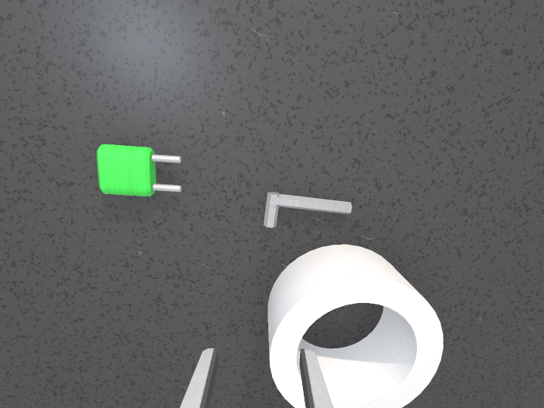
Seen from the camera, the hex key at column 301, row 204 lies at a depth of 18.7 cm.
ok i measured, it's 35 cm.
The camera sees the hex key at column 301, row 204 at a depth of 35 cm.
